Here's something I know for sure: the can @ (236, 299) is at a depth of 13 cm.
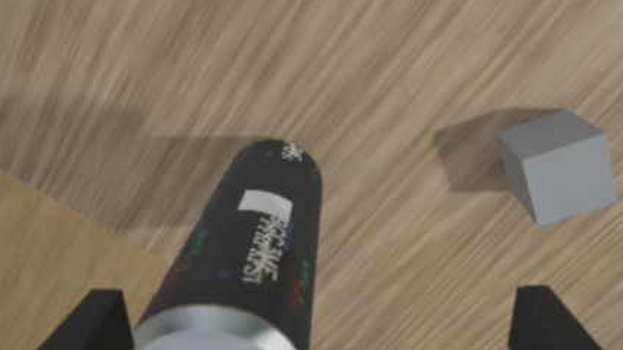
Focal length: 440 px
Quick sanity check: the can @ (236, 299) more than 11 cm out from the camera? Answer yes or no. yes
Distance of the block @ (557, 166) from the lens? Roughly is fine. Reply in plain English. The depth is 21 cm.
